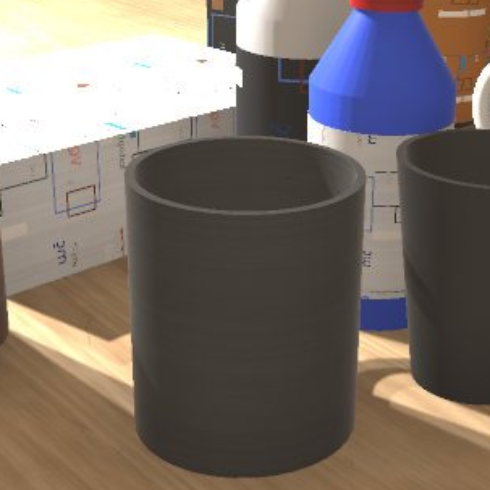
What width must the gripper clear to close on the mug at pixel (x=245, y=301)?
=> 3in.
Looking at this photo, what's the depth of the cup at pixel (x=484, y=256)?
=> 15.4in.
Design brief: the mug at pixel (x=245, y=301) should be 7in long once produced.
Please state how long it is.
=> 4.8in.
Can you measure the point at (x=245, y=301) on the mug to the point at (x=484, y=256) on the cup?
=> 3.6in.
